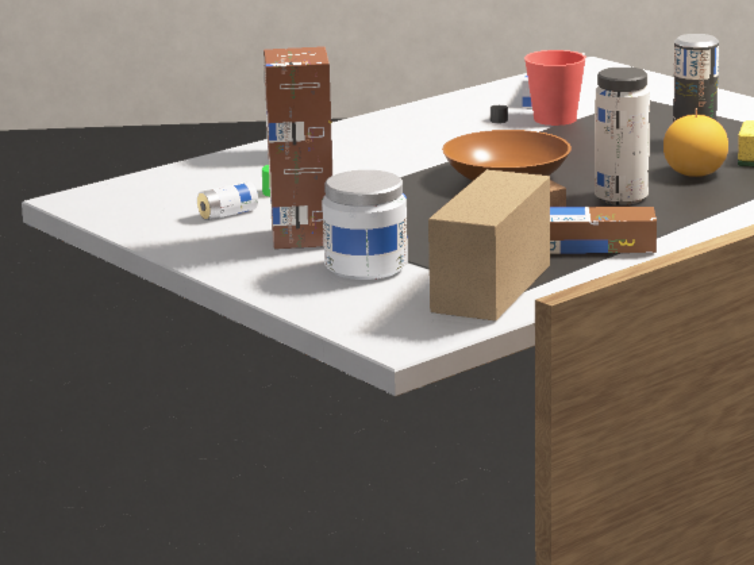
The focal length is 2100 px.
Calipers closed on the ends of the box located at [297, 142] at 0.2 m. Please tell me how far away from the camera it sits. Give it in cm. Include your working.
Physical size ≈ 20.0 cm, as given
Edge pixels: (295, 47), (304, 246)
Apparent size = √((304 − 295)² + (246 − 47)²) = 199 px
Depth = focal length × physical size / apparent size = 2100 × 20.0 / 199 = 211.1 cm
